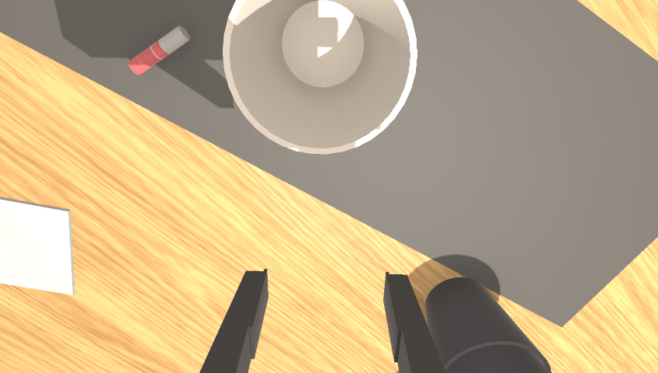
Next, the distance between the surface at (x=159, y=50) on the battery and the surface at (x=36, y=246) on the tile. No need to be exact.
20 cm
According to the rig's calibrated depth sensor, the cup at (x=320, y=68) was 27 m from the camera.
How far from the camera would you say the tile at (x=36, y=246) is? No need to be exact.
33 cm
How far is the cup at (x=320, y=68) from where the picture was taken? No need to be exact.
That 27 m doesn't fit this picture. I'd estimate 27 cm.
